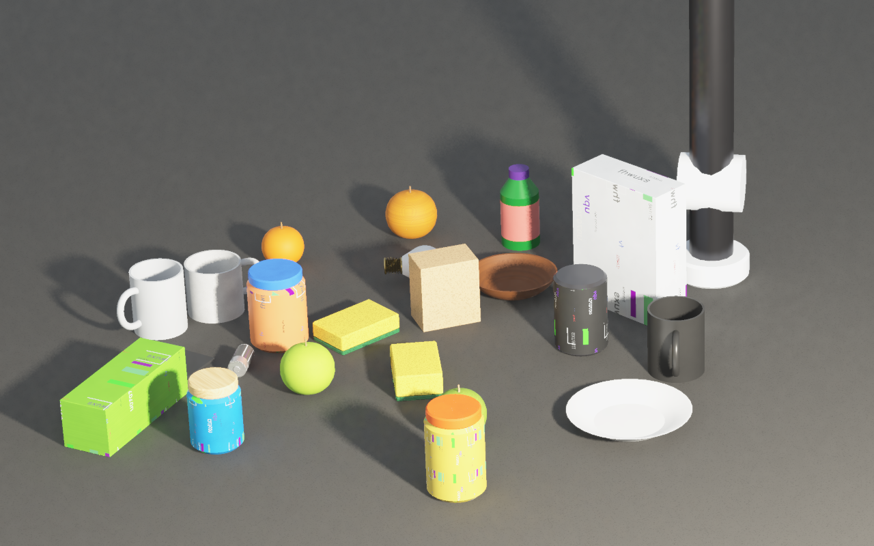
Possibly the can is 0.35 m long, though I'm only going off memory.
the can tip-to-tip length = 0.13 m
